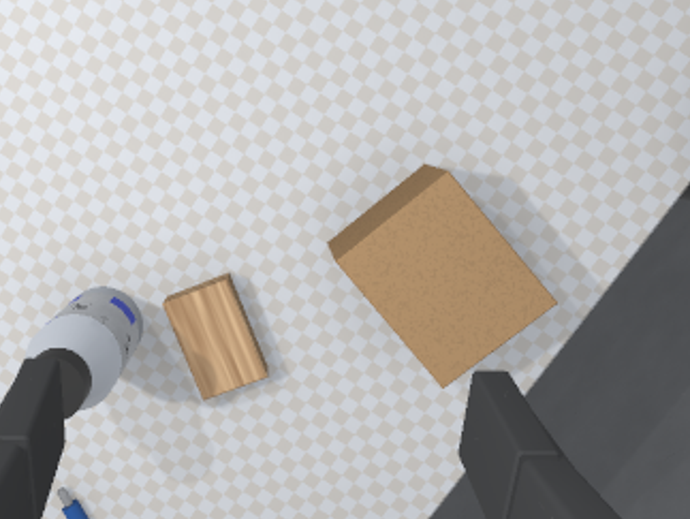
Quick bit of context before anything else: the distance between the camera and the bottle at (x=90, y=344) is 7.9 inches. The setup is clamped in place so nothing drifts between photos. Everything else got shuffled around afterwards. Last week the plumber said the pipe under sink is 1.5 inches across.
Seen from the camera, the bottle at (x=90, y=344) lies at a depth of 7.9 inches.
